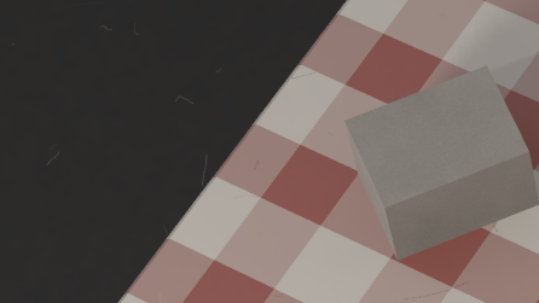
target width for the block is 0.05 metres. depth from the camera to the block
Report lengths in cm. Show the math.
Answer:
Actual size ≈ 5.1 cm
Edges: (366, 192), (518, 132)
Apparent size = sqrt((518 - 366)^2 + (192 - 132)^2) = 163 px
Focal length ≈ 4020 px
Distance = focal length * actual size / apparent size = 4020 * 5.1 / 163 = 125.8 cm
